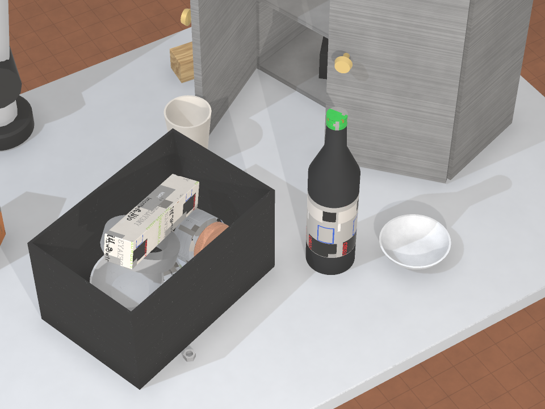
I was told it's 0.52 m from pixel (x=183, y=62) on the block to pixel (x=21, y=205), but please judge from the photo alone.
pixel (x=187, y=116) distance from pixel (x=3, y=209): 0.33 m
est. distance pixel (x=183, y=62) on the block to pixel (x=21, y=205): 0.39 m
